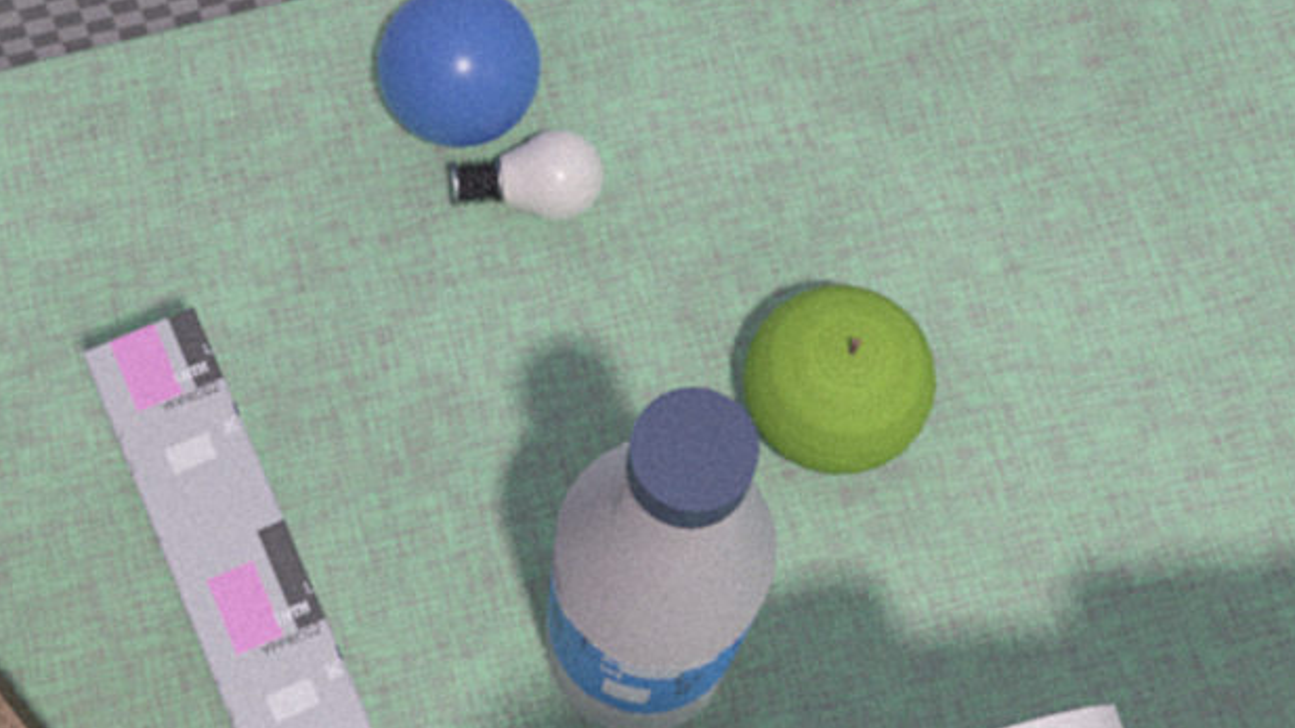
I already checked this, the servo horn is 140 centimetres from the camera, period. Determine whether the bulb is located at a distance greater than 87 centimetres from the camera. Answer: nope
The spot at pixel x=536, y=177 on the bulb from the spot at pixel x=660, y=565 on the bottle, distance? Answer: around 23 centimetres
